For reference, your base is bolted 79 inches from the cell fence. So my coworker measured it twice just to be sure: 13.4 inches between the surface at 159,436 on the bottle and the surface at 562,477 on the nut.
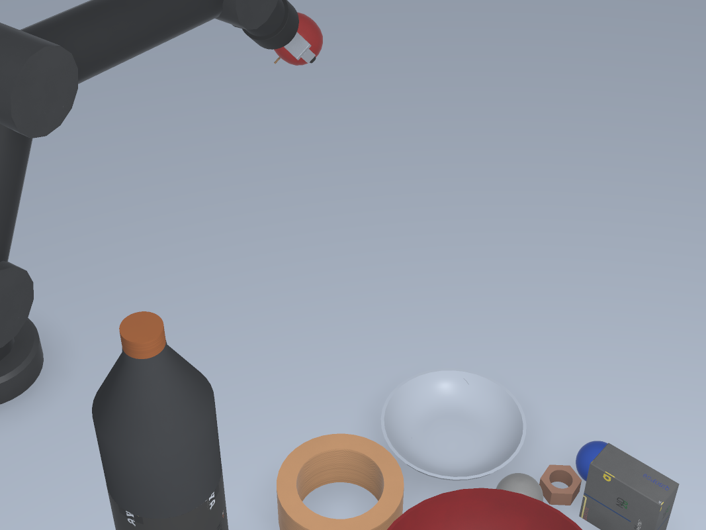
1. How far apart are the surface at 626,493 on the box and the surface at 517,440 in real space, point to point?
4 inches
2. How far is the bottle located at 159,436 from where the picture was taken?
27 inches
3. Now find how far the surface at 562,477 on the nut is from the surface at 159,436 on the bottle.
13.4 inches
